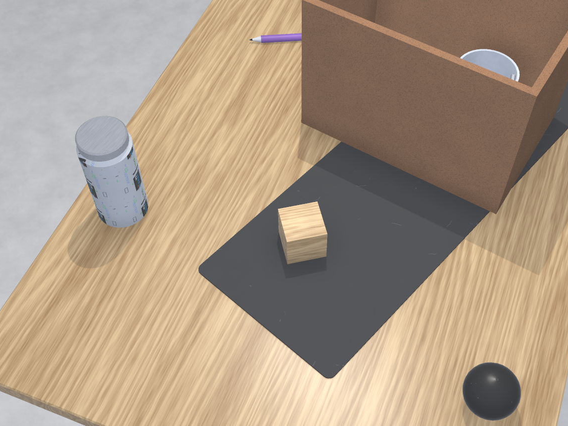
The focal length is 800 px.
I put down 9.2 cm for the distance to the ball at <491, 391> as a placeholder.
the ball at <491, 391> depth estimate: 84.3 cm
